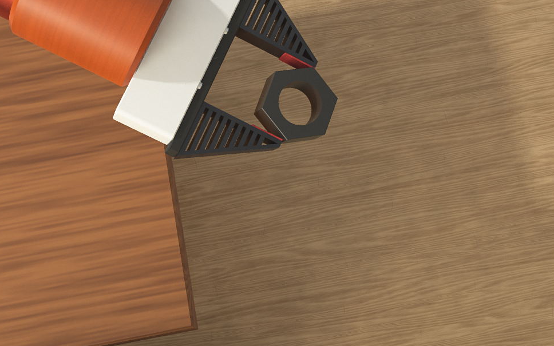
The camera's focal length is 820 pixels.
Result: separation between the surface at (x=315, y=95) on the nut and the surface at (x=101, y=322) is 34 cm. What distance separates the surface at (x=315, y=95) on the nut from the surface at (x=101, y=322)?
34 cm
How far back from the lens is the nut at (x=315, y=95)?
46.4 cm
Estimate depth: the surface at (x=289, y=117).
144.8 cm
